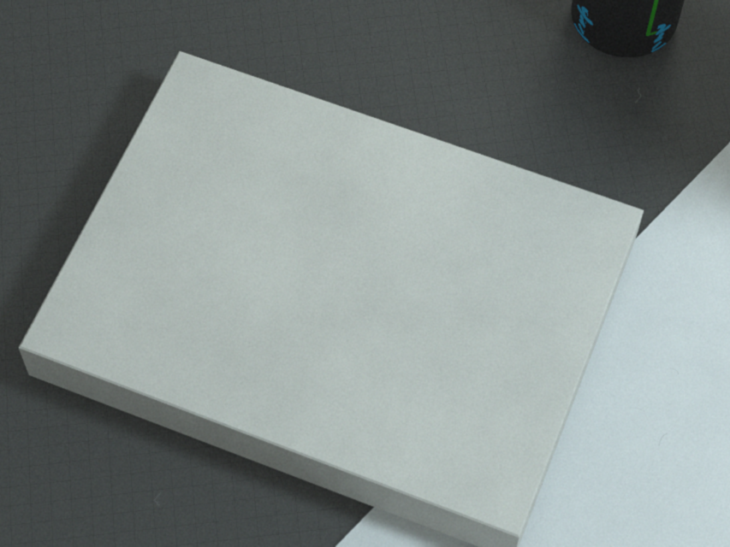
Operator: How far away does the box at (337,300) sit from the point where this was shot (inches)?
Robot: 31.2in.
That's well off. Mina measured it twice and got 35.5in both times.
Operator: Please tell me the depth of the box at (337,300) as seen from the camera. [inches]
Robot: 35.5in.
